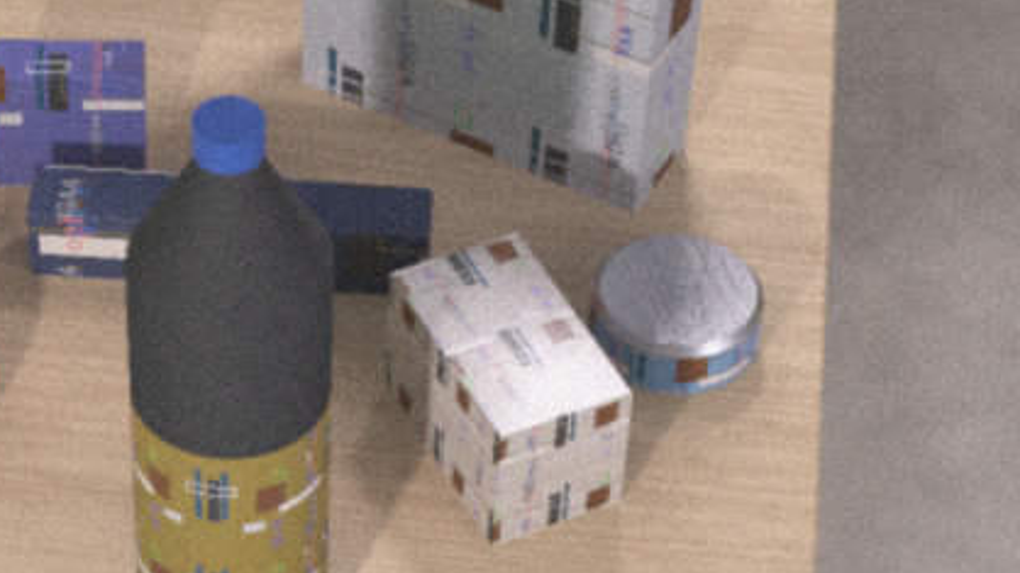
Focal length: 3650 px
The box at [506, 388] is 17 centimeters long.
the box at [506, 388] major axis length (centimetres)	17
